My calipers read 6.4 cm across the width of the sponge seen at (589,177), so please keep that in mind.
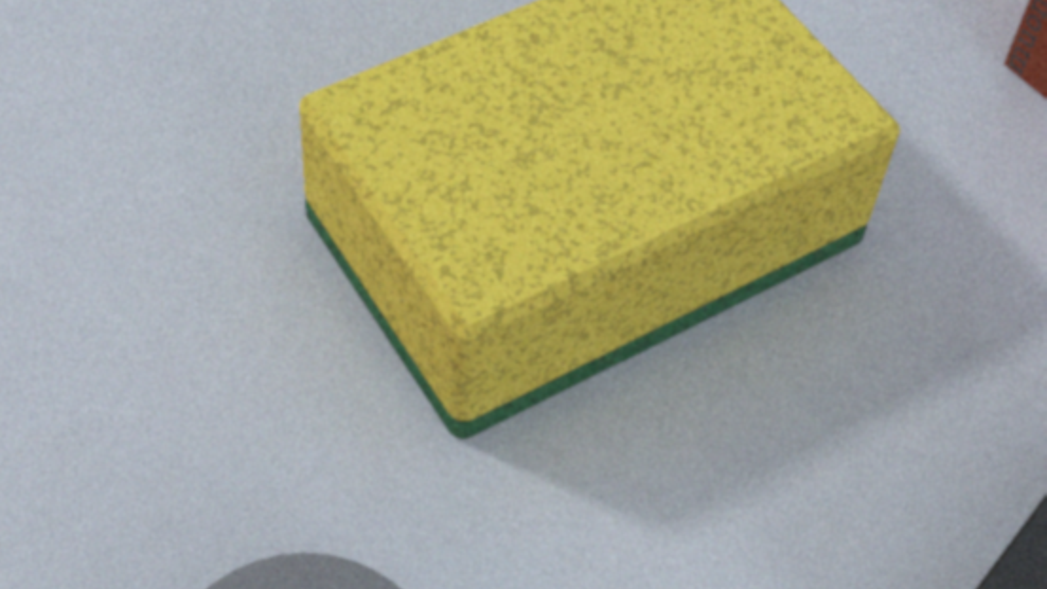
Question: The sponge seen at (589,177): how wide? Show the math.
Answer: Real span = 6.4 cm (your figure)
There's nothing to calculate: the width is 6.4 cm.
